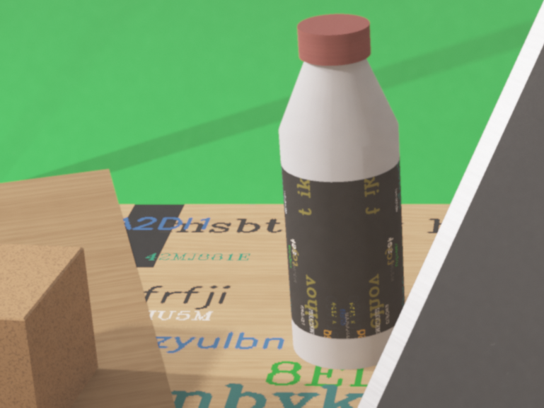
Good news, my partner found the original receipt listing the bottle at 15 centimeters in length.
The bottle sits 63.2 centimeters from the camera.
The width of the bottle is 4.9 centimeters.
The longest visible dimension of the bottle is 15 centimeters.
